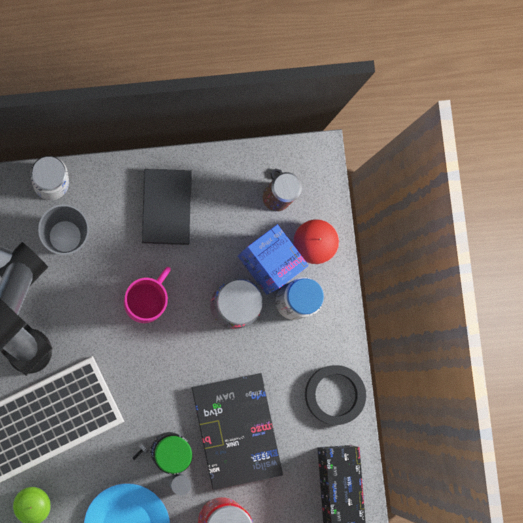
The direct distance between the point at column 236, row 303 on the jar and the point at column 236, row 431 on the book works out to 24 cm.
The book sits 238 cm from the camera.
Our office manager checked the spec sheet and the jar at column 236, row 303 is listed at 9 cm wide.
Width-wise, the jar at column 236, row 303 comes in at 9 cm.
